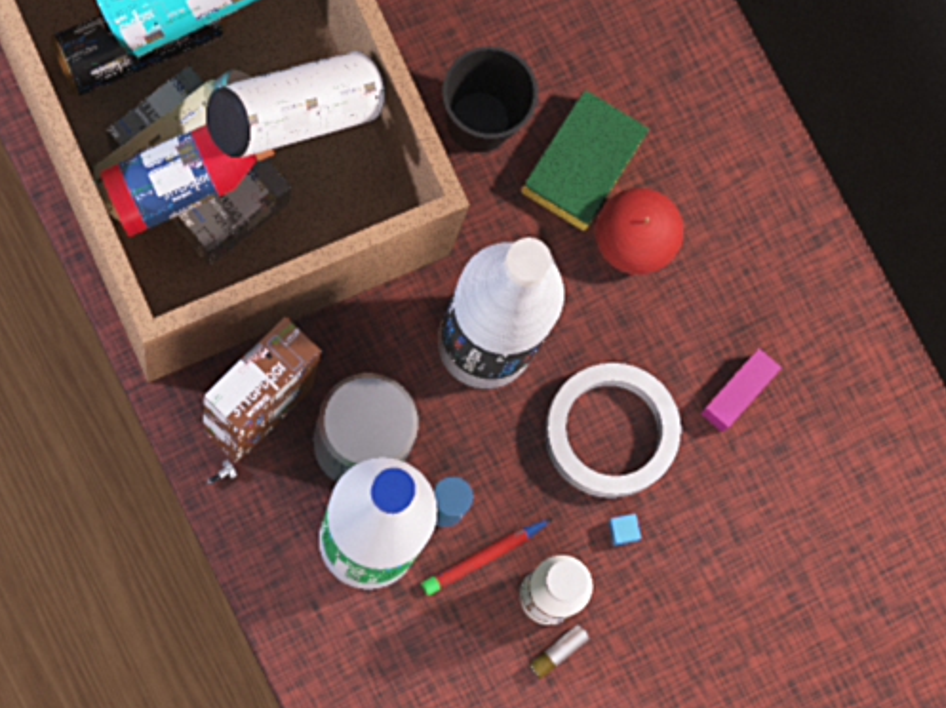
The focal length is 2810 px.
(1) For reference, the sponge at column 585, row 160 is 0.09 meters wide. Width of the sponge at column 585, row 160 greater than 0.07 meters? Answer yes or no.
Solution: Yes
